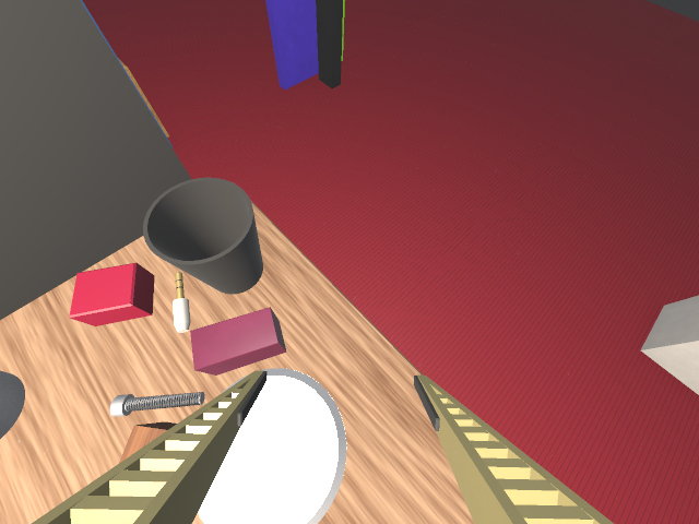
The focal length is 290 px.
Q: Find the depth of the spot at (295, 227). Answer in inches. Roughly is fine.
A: 54 inches
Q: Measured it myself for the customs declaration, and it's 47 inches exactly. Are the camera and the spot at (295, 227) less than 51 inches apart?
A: yes
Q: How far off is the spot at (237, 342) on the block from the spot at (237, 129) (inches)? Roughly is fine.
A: 59 inches
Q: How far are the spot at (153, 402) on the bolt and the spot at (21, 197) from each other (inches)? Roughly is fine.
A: 19 inches
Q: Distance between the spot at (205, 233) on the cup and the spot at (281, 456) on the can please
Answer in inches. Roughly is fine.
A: 7 inches
